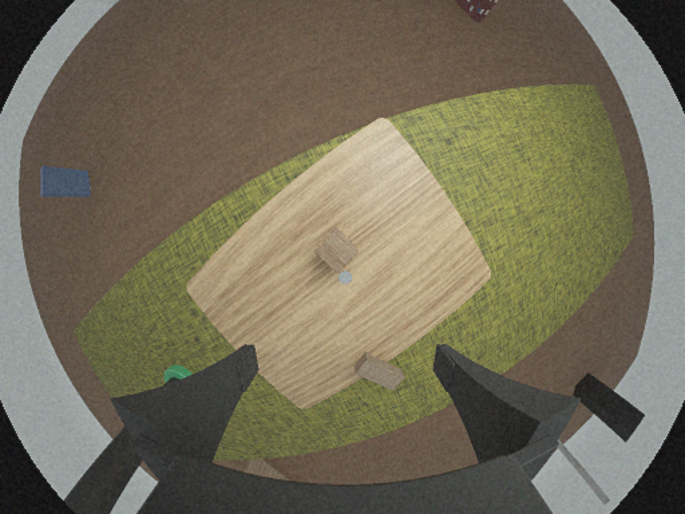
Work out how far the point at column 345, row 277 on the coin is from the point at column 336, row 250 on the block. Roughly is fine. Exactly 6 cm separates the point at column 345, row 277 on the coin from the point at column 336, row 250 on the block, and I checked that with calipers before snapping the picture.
6 cm
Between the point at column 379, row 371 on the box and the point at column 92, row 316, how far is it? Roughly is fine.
74 cm
